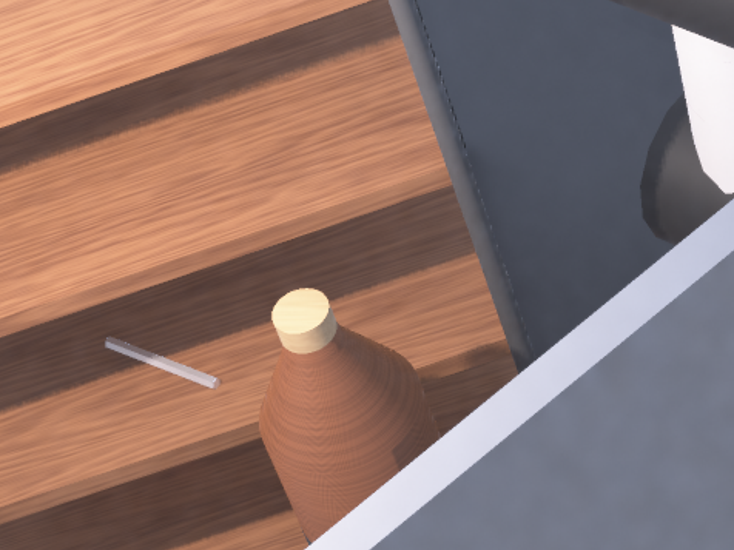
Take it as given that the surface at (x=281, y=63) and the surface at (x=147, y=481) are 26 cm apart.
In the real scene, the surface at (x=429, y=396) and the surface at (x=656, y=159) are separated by 18 cm, point to point.
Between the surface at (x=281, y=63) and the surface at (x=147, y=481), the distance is 26 cm.
